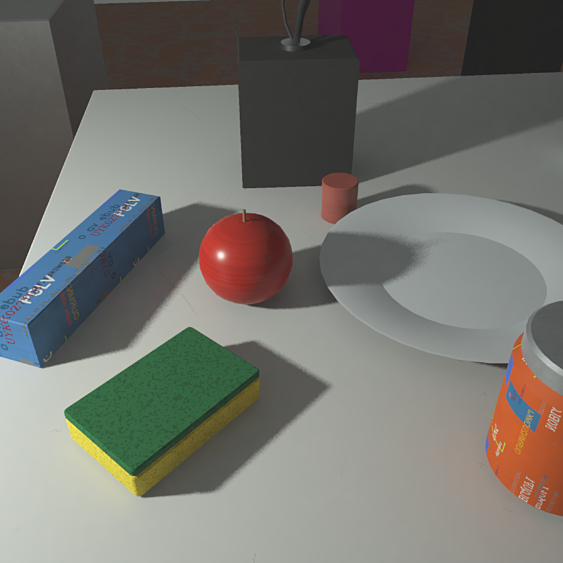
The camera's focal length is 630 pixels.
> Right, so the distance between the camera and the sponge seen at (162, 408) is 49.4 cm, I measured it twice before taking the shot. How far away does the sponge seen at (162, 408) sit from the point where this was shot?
49.4 cm.
